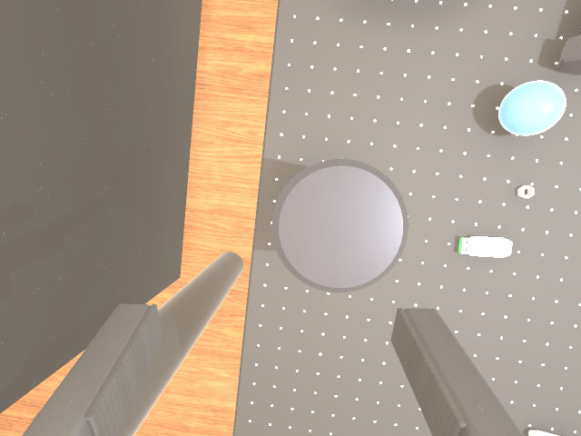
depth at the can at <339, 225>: 163mm.
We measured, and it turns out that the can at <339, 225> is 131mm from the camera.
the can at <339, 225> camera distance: 131mm.
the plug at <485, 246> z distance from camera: 213mm.
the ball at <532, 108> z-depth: 181mm.
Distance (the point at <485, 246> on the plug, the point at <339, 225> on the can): 138mm.
